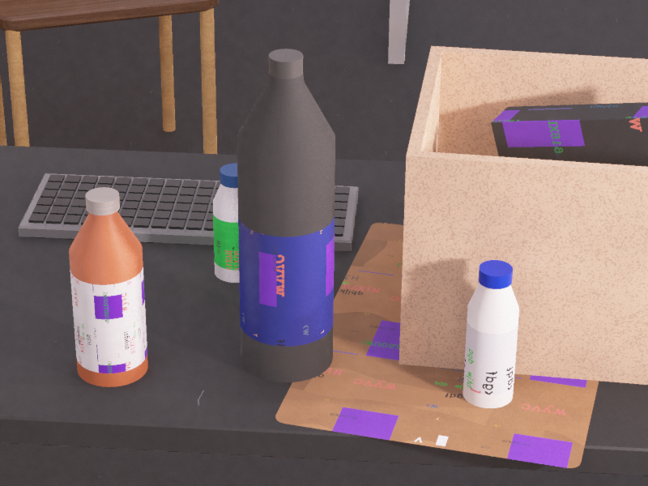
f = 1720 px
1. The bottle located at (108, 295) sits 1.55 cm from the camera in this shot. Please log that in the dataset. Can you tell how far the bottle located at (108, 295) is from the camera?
It looks closer to 1.55 metres, so I'd double-check that 1.55 cm.
